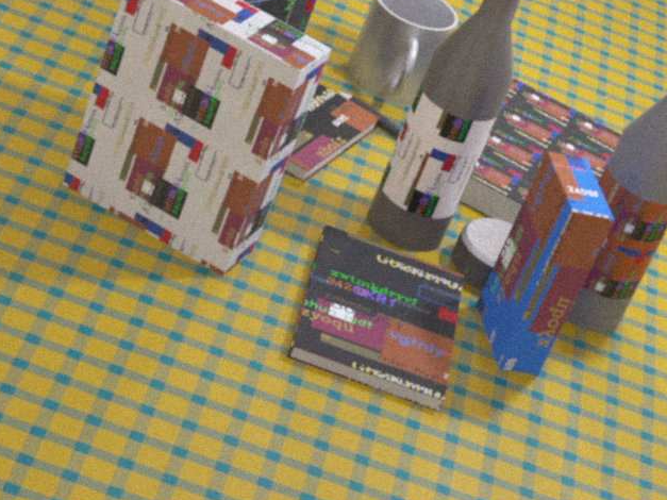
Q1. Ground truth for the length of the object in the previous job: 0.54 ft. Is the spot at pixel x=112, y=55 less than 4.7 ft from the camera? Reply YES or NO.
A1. NO

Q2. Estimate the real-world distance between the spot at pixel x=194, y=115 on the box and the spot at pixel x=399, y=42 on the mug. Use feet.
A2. 1.4 ft

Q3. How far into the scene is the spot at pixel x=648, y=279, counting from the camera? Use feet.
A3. 6.6 ft

